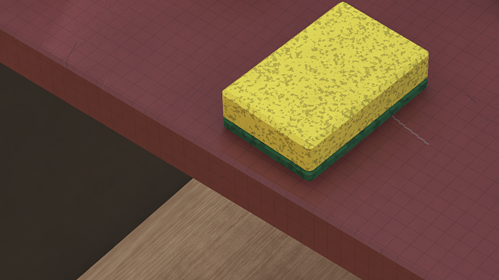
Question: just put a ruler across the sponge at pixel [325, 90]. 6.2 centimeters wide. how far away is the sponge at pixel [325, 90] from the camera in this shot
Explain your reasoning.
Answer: Actual size = 6.2 cm, as given
Opposite edges: (287, 41), (365, 137)
Size in the image = sqrt((365 - 287)**2 + (137 - 41)**2) = 124 px
Focal length ~ 1970 px
Depth = focal length * actual size / size in the image = 1970 * 6.2 / 124 = 98.5 cm
